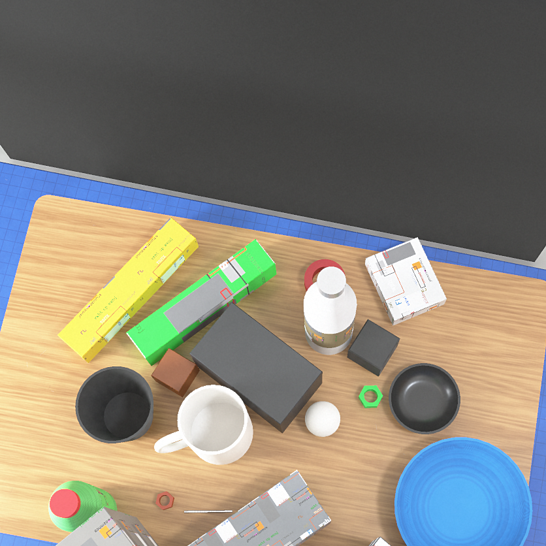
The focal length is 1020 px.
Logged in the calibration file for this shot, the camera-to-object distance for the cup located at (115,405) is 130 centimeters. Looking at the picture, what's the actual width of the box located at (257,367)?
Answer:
about 8.5 centimeters
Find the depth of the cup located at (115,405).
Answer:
130 centimeters
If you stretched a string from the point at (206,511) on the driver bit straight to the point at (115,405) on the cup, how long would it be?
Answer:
about 17.8 centimeters
